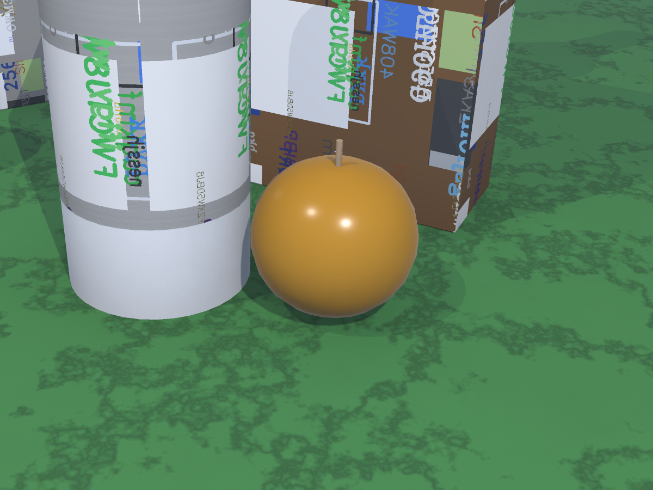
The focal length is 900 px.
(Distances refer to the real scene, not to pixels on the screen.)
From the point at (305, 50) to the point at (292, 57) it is 0.8 centimetres.
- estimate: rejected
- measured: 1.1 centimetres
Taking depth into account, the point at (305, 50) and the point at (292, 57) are 1.1 centimetres apart.
